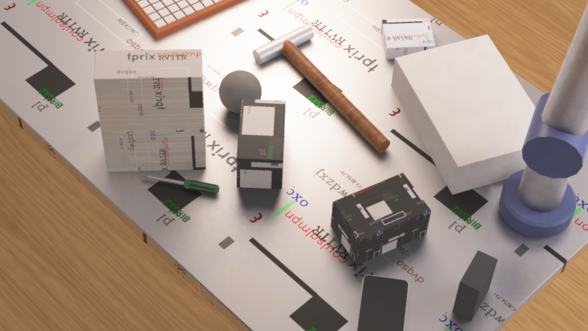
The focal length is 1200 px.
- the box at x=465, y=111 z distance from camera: 188 cm
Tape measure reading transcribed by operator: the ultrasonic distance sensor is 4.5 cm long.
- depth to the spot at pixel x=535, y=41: 314 cm
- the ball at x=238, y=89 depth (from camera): 190 cm
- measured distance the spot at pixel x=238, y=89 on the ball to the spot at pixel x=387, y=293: 41 cm
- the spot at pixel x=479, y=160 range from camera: 182 cm
